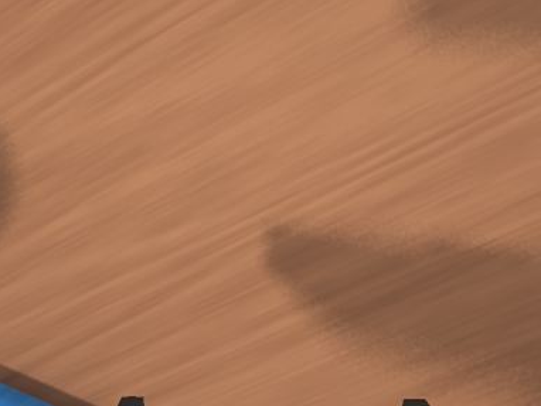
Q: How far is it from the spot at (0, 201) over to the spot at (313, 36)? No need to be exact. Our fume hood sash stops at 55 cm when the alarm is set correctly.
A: 12 cm.
